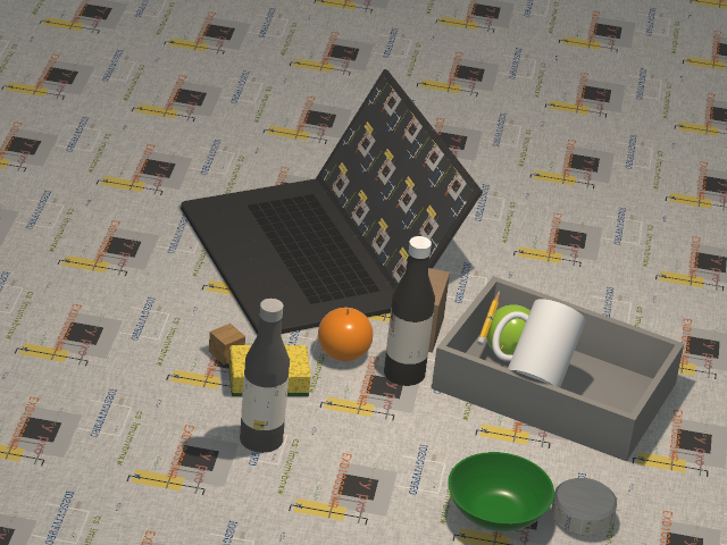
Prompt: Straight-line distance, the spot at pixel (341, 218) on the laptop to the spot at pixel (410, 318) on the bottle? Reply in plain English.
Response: About 0.41 metres apart.

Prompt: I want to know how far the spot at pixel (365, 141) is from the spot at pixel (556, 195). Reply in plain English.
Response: My estimate is 0.34 metres.

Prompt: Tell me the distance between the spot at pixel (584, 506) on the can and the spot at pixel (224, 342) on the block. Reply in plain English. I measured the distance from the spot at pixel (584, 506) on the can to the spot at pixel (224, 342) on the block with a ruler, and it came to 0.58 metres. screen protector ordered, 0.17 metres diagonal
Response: The answer is 0.58 metres.

